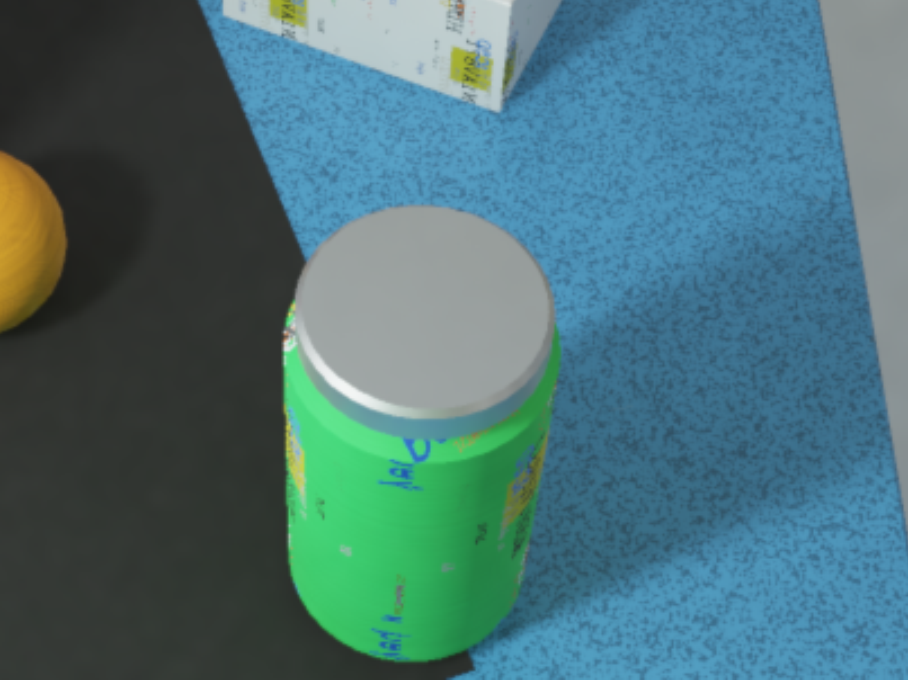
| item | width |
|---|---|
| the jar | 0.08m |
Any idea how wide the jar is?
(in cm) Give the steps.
True span ≈ 8.0 cm (your figure)
There's nothing to calculate: the width is 8.0 cm.
